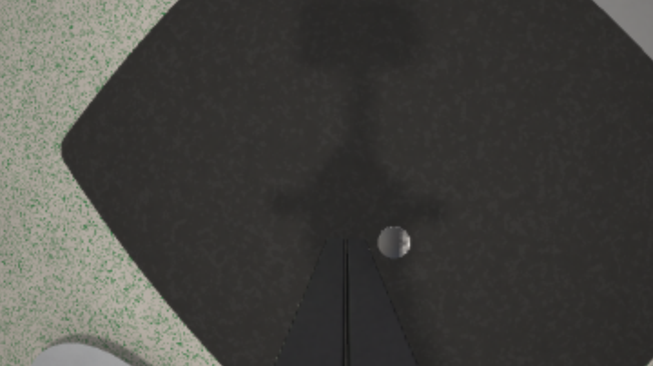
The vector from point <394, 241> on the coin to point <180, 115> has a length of 18 cm.
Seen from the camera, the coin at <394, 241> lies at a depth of 30 cm.
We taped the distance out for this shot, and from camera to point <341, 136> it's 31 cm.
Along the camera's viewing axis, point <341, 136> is 31 cm out.
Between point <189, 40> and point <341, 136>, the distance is 15 cm.
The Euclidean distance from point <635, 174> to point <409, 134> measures 17 cm.
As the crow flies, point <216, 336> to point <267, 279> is 6 cm.
